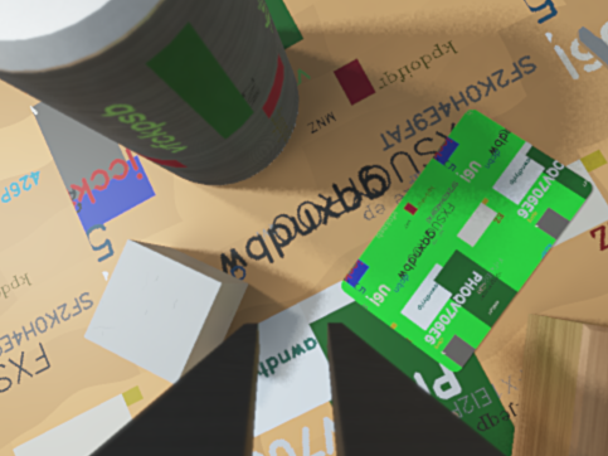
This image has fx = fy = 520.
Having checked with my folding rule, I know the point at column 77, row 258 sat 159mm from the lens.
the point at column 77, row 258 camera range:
159mm
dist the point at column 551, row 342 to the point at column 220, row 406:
83mm
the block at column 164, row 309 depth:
126mm
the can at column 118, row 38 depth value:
69mm
